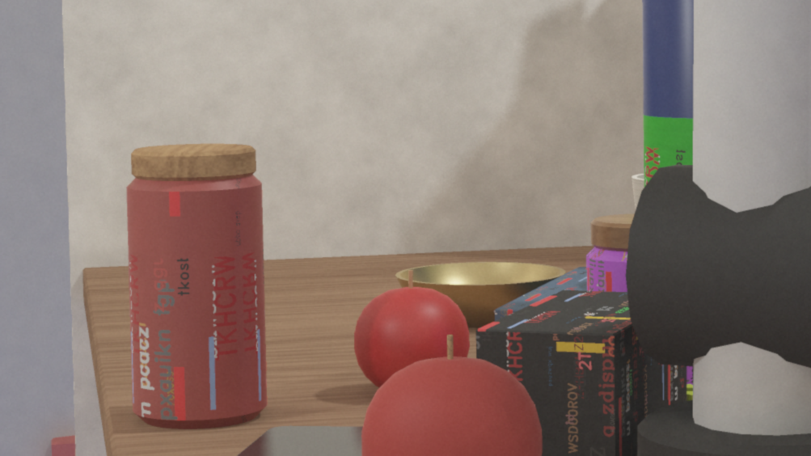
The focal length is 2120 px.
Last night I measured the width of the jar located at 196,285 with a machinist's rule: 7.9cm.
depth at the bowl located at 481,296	158.9cm
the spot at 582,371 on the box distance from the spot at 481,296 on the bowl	50.8cm
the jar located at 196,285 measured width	7.9cm
